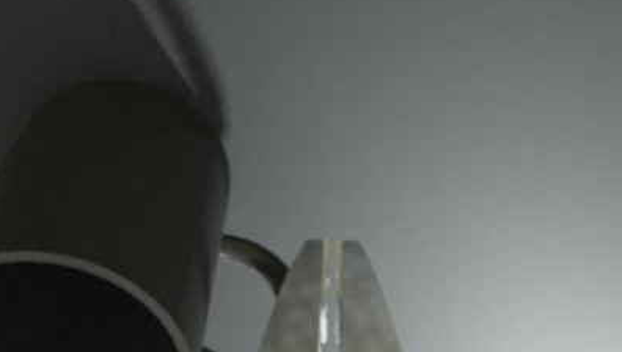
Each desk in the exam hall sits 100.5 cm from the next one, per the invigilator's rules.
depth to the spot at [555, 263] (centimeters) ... 36.7
